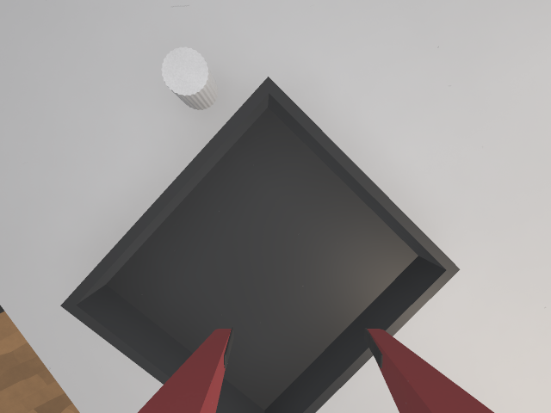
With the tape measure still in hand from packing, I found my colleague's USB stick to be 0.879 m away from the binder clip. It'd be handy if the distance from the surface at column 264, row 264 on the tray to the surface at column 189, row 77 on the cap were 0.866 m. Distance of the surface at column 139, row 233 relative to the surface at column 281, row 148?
0.099 m
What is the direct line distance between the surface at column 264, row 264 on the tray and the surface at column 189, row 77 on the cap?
0.122 m
